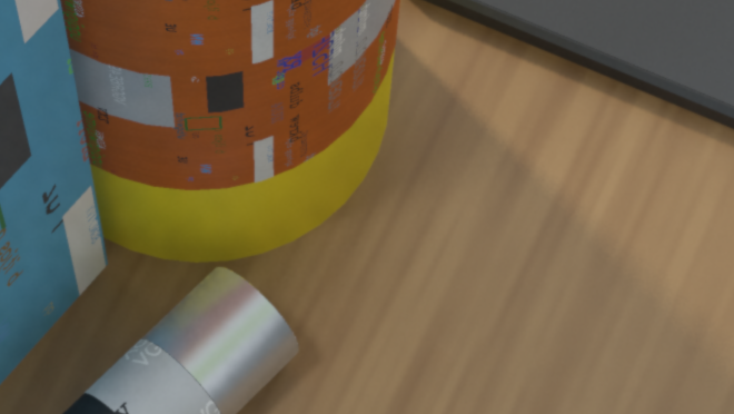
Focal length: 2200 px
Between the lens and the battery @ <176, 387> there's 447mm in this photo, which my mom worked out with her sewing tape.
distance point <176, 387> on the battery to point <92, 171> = 48mm
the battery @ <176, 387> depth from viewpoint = 447mm
